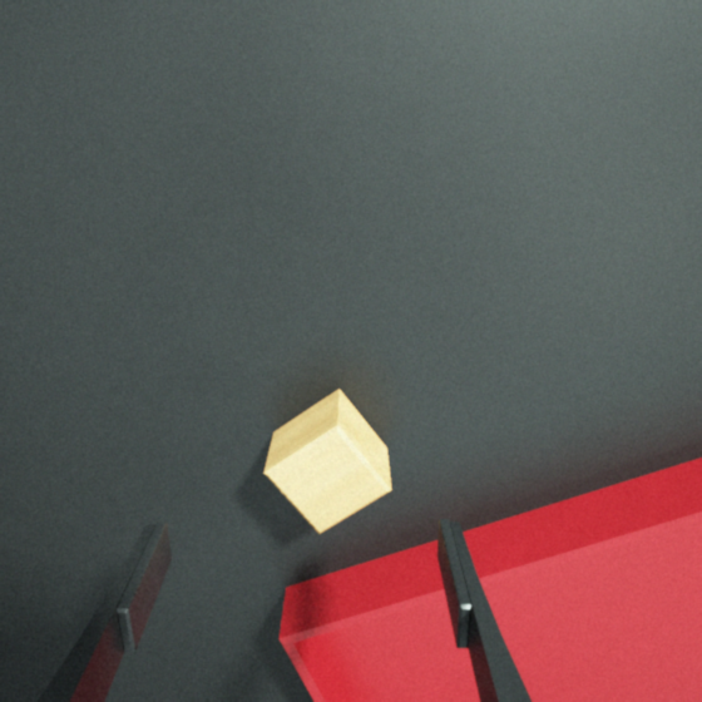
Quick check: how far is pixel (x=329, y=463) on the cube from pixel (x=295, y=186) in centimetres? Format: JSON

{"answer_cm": 7.9}

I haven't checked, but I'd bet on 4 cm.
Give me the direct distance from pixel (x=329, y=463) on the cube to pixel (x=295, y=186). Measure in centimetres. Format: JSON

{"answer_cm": 7.9}

